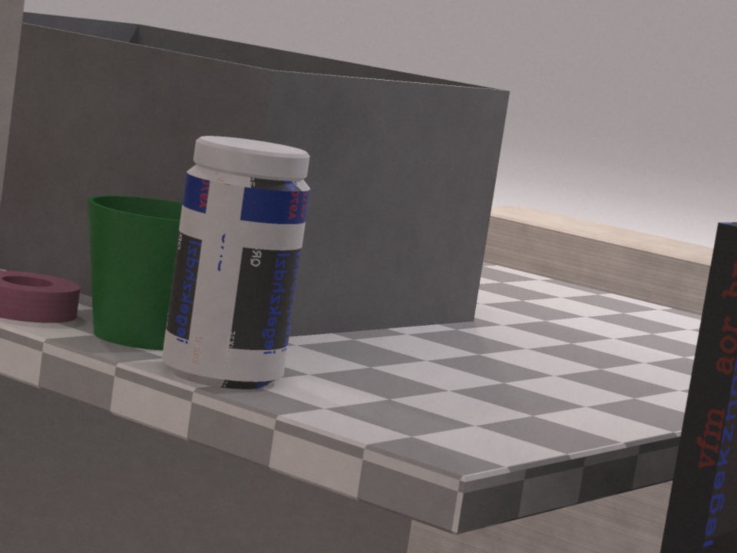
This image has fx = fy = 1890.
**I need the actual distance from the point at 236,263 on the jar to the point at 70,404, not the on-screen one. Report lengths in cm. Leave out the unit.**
327

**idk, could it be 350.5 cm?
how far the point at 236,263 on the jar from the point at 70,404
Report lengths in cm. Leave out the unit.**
327

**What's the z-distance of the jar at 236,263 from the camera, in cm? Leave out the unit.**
102.9

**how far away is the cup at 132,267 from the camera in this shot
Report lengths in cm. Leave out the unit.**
110.2

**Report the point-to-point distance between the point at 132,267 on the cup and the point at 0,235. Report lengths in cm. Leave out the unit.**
24.2

